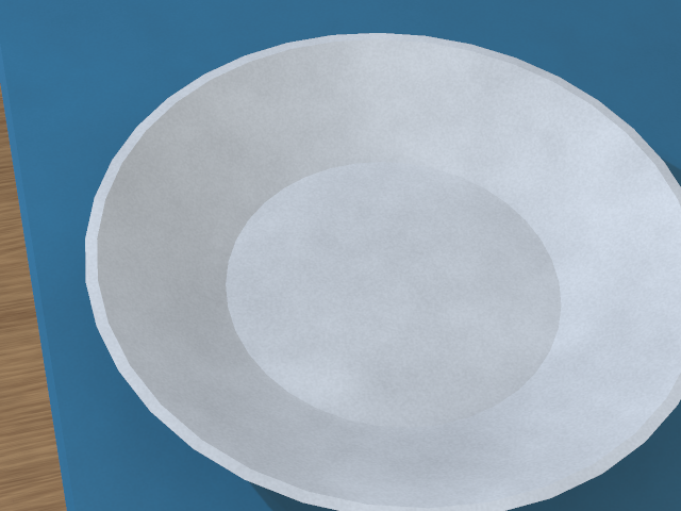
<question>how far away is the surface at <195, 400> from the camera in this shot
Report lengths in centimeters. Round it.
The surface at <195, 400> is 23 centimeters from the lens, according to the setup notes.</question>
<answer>23 centimeters</answer>
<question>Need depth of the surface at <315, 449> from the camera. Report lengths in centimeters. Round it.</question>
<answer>~23 centimeters</answer>
